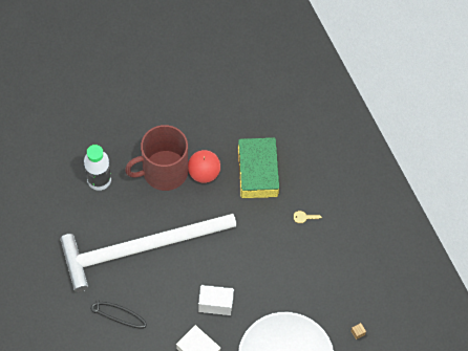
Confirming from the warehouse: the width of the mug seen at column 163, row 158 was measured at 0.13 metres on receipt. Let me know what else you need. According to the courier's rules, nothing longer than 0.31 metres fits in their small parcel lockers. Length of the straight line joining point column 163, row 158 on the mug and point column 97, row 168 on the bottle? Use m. 0.21 metres
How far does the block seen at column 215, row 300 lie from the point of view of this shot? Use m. 3.1 metres
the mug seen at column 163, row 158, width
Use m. 0.13 metres
